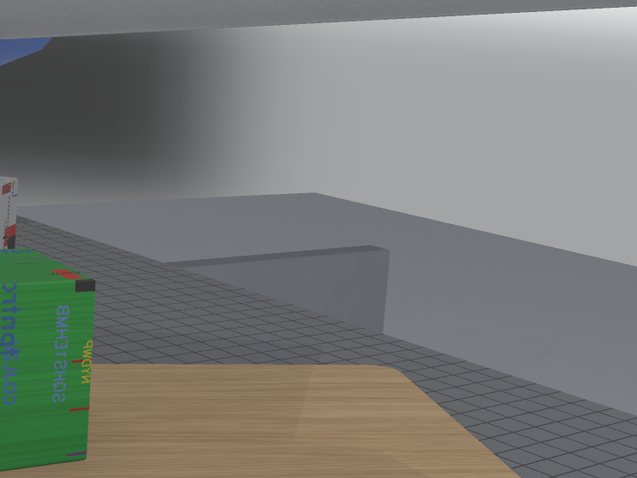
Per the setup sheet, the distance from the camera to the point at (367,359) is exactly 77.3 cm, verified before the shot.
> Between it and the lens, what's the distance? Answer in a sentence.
The depth is 77.3 cm.
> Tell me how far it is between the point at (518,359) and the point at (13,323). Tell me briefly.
335.2 cm
